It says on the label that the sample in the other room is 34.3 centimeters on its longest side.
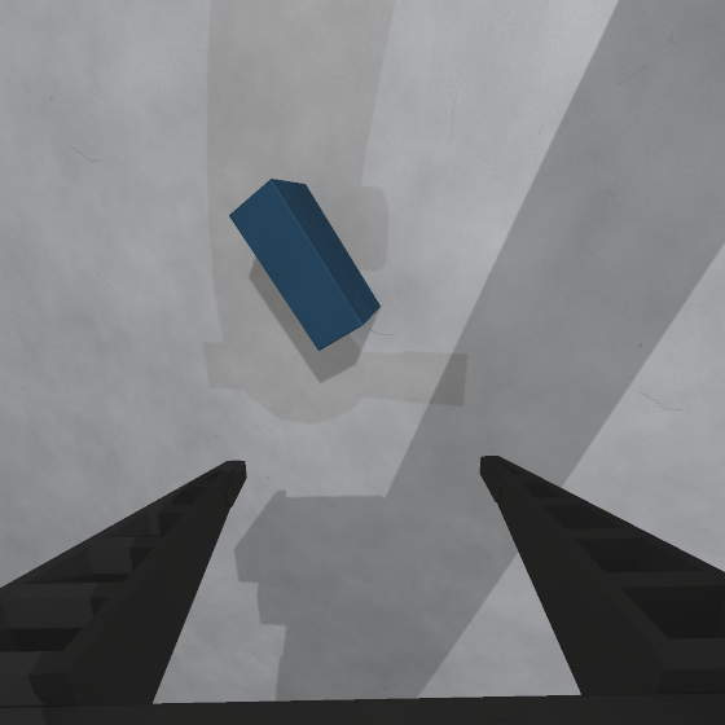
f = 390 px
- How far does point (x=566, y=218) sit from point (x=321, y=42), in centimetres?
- ~13.1 centimeters
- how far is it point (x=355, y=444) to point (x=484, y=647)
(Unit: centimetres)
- ~17.8 centimeters
